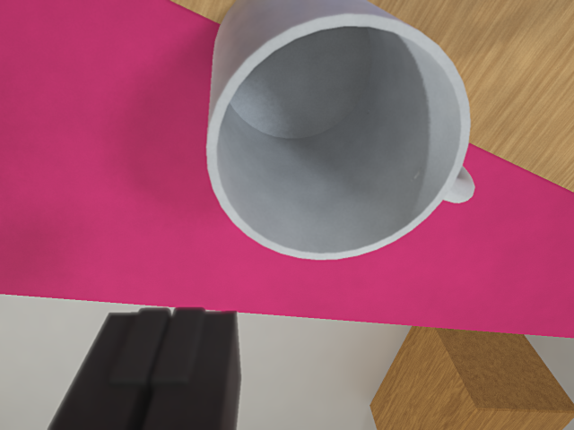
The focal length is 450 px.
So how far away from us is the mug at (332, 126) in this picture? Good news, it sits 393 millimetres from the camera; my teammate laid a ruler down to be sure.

393 millimetres

